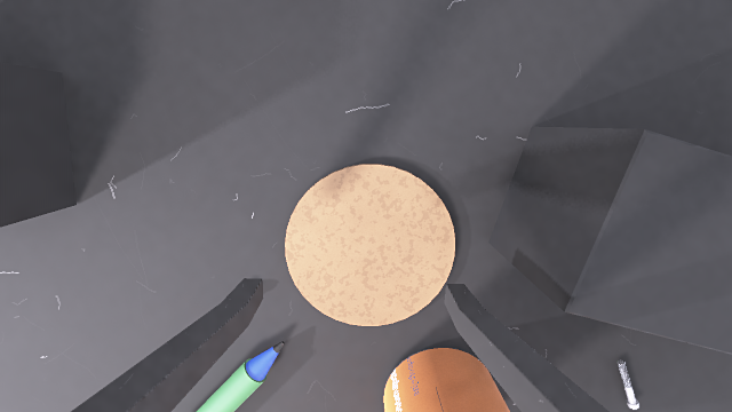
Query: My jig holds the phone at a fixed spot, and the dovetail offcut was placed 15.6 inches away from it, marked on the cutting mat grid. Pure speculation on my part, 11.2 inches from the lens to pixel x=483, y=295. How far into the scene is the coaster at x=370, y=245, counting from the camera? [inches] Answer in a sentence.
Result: I'd say 7.6 inches.
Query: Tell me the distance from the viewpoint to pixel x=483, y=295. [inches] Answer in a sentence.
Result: The camera is 8.1 inches from pixel x=483, y=295.
